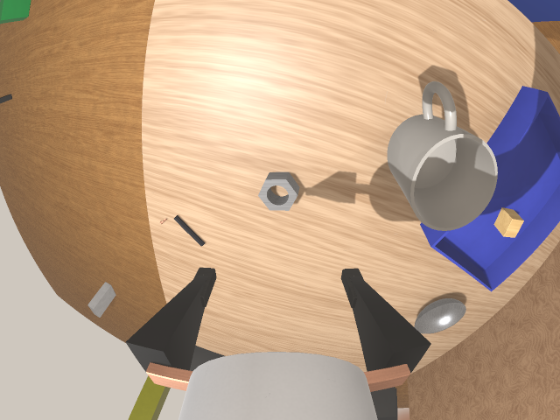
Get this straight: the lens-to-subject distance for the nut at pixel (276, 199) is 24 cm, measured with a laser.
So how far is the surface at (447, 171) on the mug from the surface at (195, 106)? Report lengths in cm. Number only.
26.3

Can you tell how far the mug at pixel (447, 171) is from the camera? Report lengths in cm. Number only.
19.2

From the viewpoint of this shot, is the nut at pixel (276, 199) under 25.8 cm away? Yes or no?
yes

